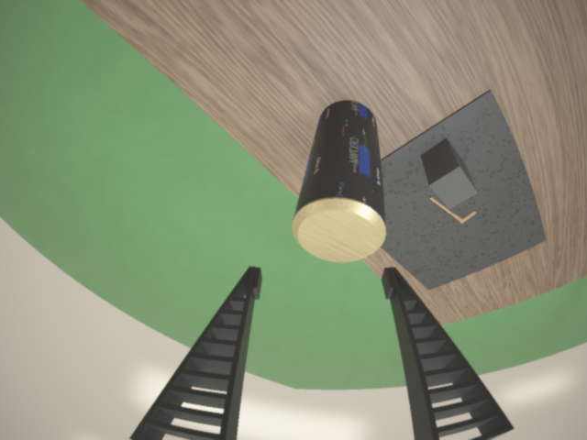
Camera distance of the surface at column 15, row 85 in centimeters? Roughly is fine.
90 cm from the camera.

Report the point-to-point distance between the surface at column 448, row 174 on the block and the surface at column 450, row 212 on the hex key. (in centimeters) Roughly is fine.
Just about 10 cm.

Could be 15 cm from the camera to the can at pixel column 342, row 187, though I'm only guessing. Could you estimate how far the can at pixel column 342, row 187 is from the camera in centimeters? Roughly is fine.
I'd estimate 14 cm.

